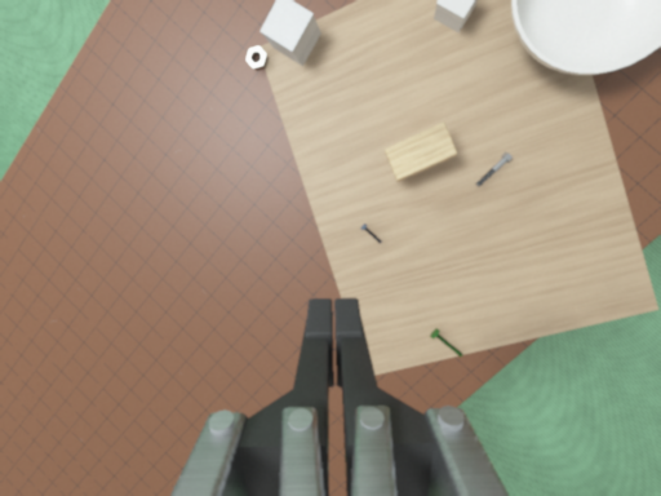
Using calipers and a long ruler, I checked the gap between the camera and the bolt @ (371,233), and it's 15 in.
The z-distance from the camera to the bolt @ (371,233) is 15 in.
